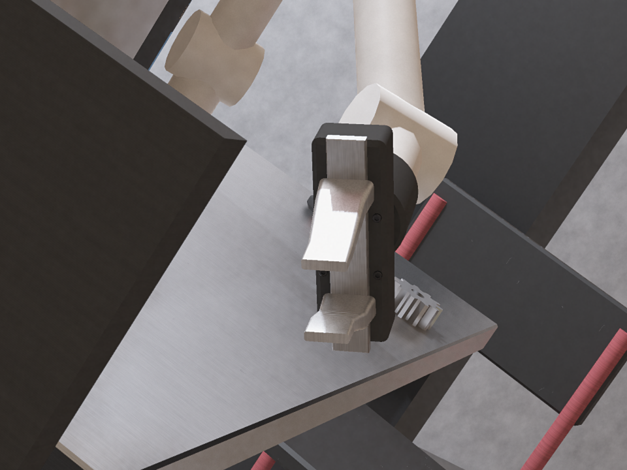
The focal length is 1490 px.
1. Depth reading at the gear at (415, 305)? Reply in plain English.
The camera is separated from the gear at (415, 305) by 122.2 centimetres.
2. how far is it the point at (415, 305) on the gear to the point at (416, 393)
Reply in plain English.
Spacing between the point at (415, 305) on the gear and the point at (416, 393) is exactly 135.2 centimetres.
The distance from the point at (415, 305) on the gear to the point at (416, 393) is 135.2 centimetres.
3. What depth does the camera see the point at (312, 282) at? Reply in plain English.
Relative to the camera, the point at (312, 282) sits at a depth of 115.5 centimetres.
